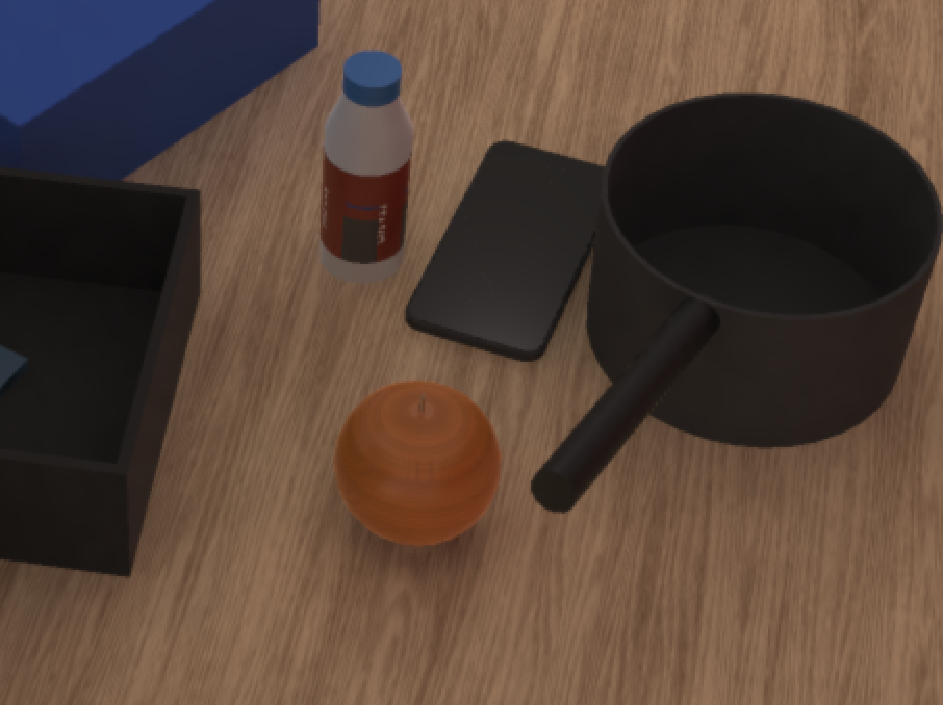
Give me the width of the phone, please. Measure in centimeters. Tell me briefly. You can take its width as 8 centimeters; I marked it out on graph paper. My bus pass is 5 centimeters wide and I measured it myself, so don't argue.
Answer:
Using the given value, 8 centimeters.
